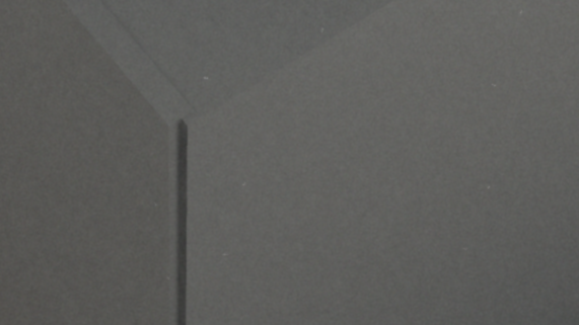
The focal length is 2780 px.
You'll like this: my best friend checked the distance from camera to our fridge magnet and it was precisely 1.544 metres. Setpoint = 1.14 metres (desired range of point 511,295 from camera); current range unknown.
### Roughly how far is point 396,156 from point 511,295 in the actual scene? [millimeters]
218

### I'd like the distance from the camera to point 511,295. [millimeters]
1272

